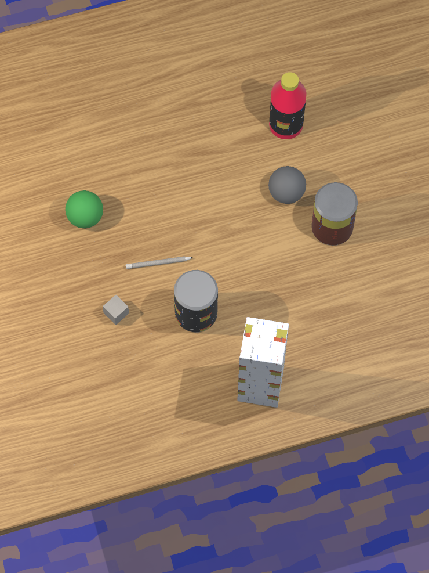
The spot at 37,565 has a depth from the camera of 390 centimetres.
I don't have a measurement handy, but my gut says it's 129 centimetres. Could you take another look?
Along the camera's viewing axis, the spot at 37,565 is 390 centimetres out.
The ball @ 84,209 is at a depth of 334 centimetres.
